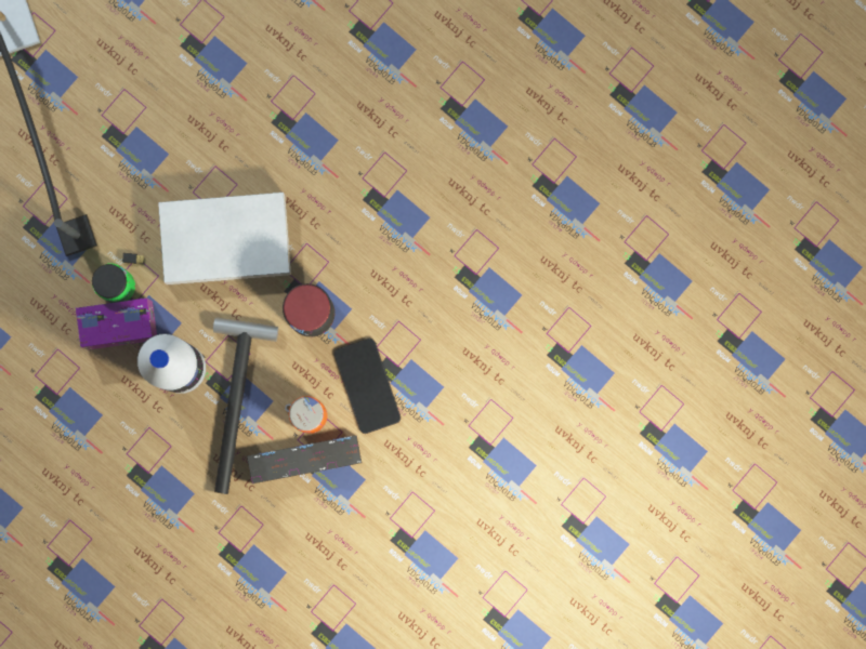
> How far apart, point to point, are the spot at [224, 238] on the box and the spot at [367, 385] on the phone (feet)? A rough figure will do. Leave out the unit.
1
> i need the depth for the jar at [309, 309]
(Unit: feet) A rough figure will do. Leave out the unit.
13
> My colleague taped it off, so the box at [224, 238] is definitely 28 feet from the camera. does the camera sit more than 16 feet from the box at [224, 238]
yes
